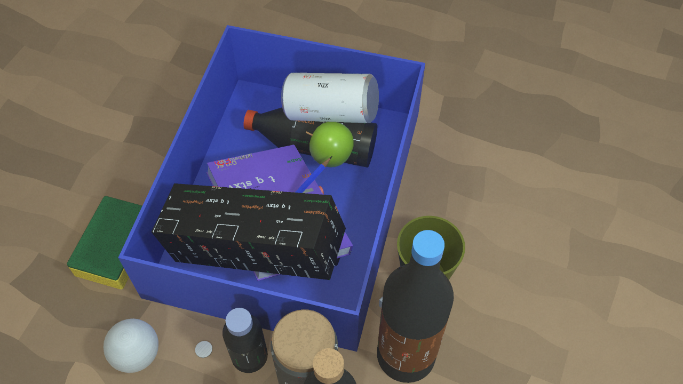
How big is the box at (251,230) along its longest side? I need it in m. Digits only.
0.226

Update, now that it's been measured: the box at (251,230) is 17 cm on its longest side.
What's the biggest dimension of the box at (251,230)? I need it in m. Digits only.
0.17

